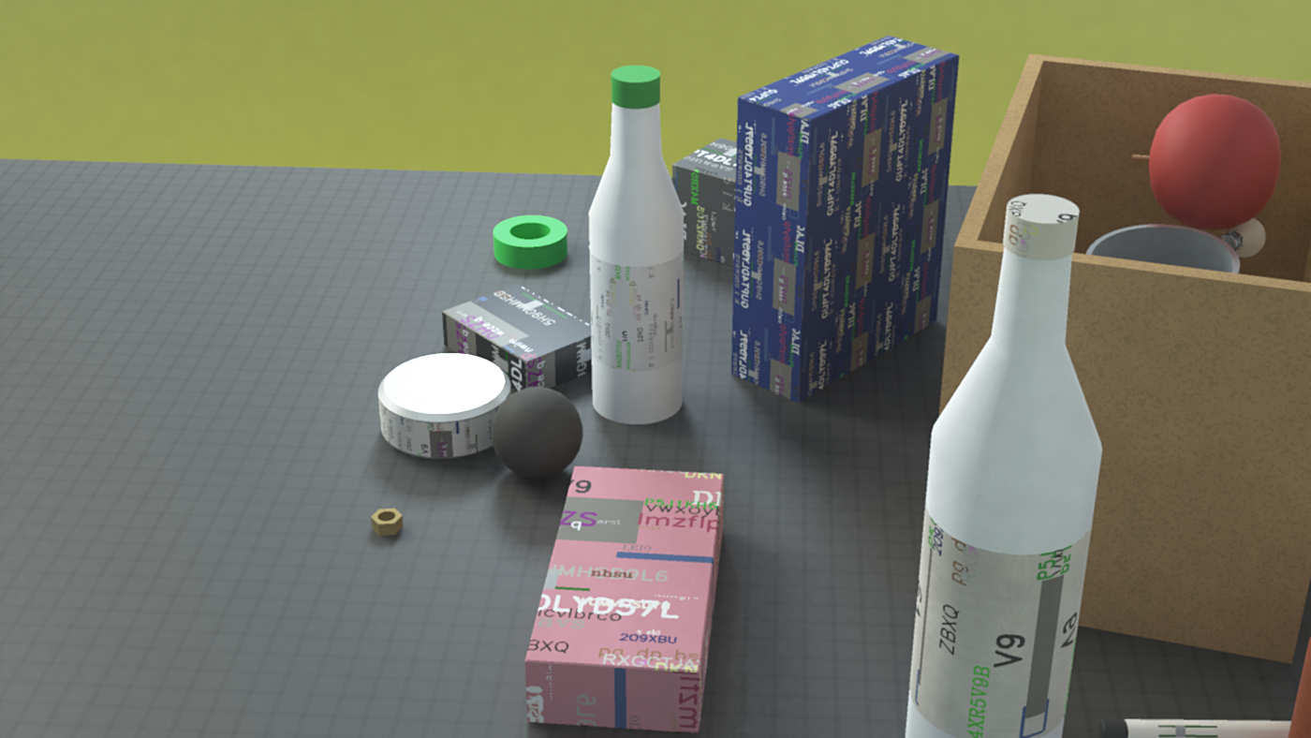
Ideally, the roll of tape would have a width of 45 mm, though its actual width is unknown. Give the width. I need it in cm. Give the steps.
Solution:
Depth ≈ 140.1 cm
Edge pixels: (493, 242), (567, 242)
Span in pixels = 567 - 493 = 74 px
Focal length ≈ 1830 px
Actual span = depth × span in pixels / focal length = 140.1 × 74 / 1830 = 5.7 cm
